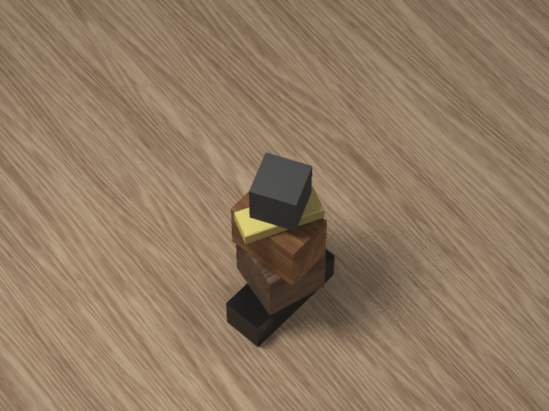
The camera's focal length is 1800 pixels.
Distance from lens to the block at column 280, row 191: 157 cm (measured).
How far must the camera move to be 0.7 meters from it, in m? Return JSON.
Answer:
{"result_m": 0.87}
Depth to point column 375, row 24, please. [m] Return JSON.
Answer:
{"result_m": 1.94}
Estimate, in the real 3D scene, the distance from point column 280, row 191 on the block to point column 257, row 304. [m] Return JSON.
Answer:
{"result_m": 0.18}
